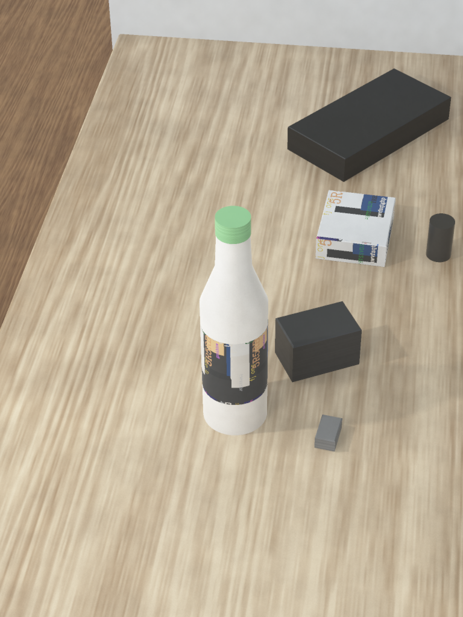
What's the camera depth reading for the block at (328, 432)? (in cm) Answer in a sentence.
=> That's 121.2 centimetres.
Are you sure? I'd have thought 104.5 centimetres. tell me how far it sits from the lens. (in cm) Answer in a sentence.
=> I'd say 121.2 centimetres.
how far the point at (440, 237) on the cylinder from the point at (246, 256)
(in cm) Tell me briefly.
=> Looks like 34.7 centimetres.
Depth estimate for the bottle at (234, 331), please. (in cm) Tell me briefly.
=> About 114.5 centimetres.
